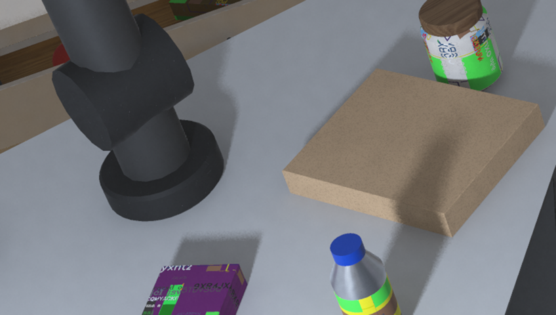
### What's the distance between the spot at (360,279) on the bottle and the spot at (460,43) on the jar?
roughly 0.36 meters

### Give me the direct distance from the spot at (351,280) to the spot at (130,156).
roughly 0.37 meters

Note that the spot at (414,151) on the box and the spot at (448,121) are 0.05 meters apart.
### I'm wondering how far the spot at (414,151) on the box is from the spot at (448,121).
0.05 meters

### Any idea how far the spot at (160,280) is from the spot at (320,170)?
roughly 0.2 meters

